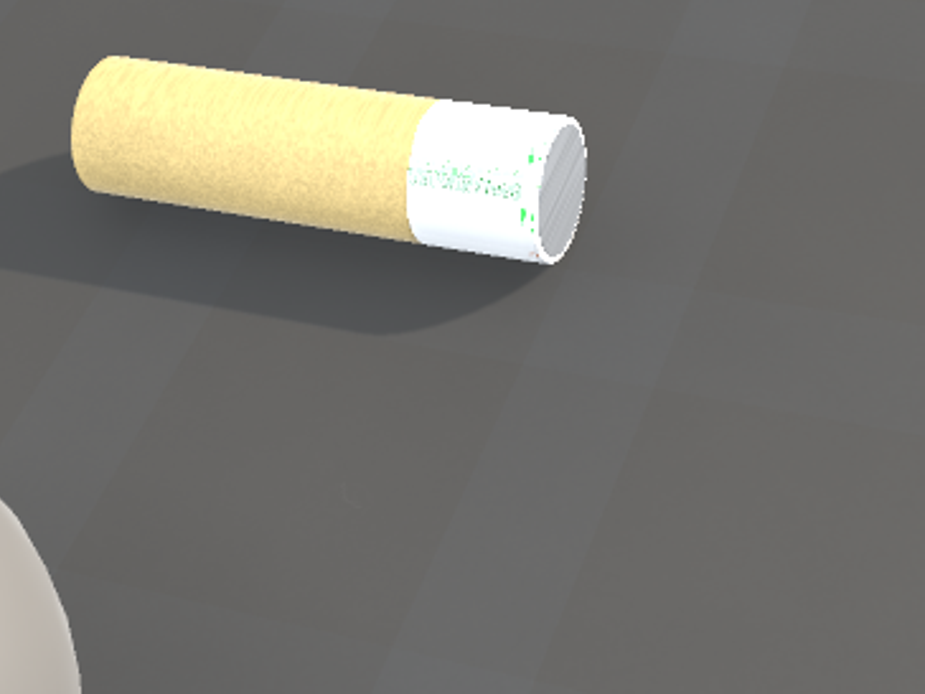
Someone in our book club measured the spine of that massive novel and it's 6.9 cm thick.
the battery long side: 7 cm
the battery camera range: 29 cm
